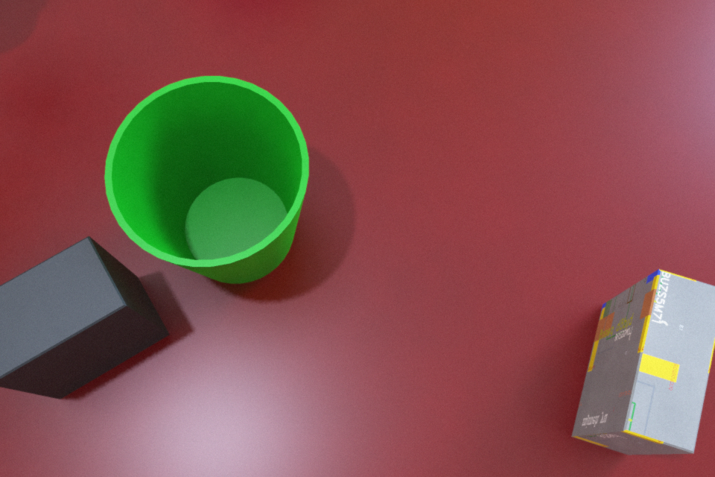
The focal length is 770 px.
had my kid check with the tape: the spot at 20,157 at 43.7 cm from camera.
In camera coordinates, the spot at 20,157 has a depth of 43.7 cm.
